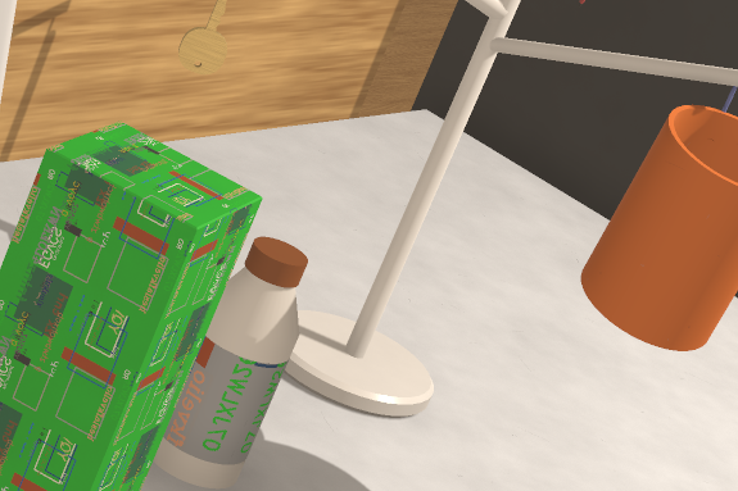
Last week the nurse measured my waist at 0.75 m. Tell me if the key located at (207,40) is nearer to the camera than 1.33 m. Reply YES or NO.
NO.
